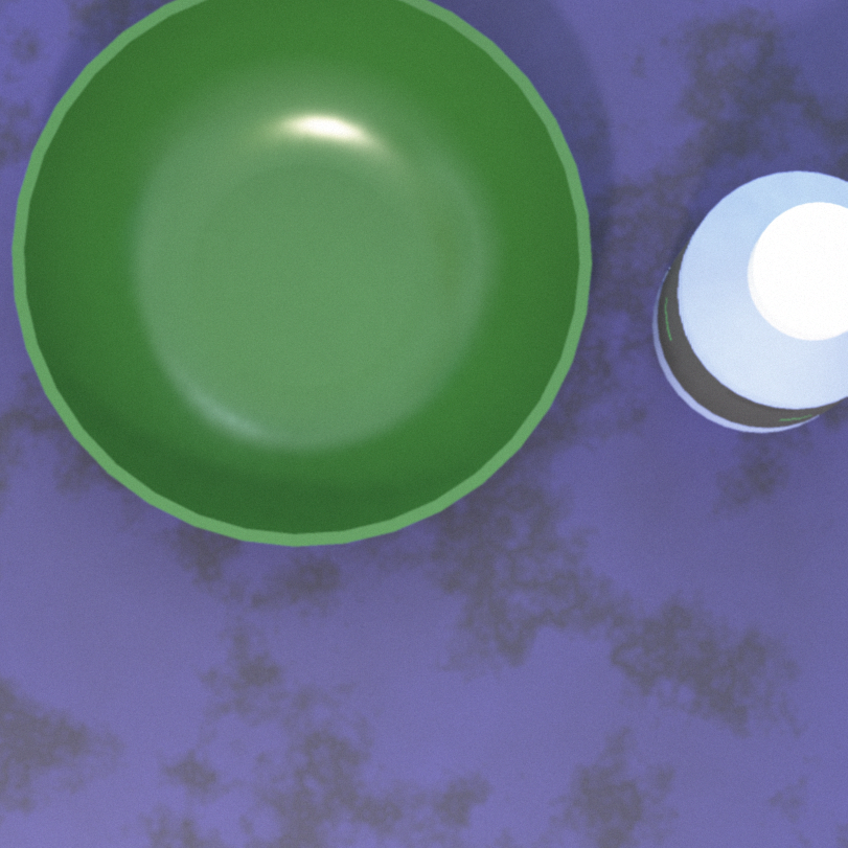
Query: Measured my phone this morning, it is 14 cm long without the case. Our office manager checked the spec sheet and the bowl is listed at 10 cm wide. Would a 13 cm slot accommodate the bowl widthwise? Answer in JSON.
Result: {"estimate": true}
